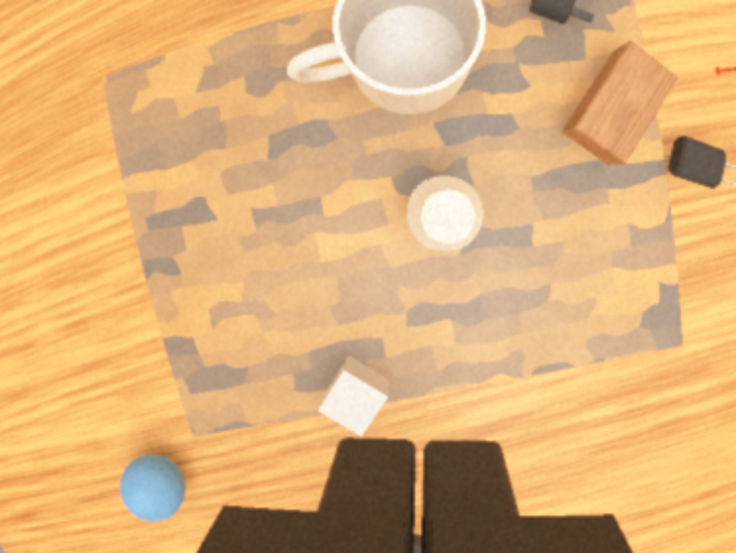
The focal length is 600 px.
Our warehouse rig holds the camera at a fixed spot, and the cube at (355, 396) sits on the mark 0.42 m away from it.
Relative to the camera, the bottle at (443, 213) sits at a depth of 0.33 m.
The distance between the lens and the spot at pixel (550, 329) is 0.44 m.
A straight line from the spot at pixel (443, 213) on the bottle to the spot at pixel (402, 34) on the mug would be 0.16 m long.
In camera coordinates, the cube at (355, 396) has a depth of 0.42 m.
